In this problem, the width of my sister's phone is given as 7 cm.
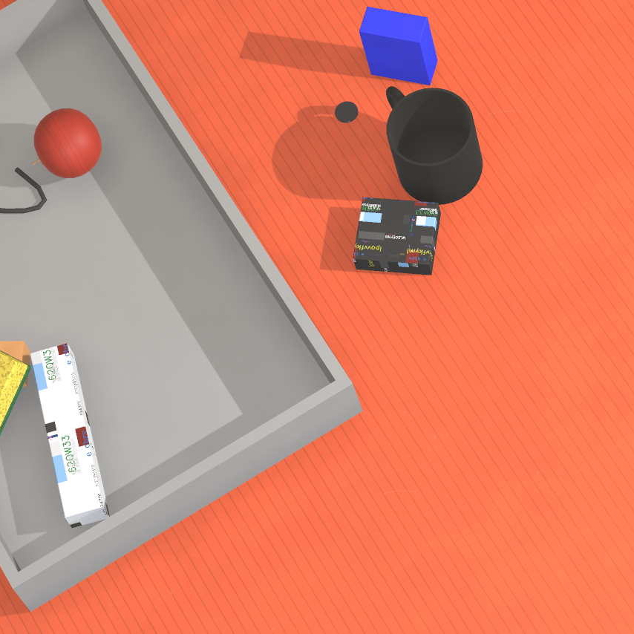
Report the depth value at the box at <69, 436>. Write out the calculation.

Real size ≈ 4.4 cm
Edges: (48, 440), (89, 430)
Size in the image = √((89 − 48)² + (440 − 430)²) = 42 px
Focal length ≈ 2930 px
Depth = focal length × real size ÷ size in the image = 2930 × 4.4 ÷ 42 = 307.0 cm
